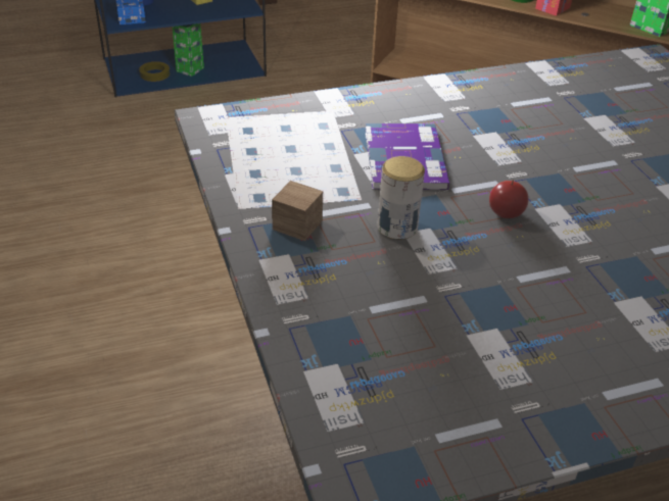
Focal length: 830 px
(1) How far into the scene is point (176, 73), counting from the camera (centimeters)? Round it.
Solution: 313
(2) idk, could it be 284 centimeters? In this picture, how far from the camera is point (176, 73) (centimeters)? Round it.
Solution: 313
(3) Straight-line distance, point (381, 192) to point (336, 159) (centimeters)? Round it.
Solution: 23
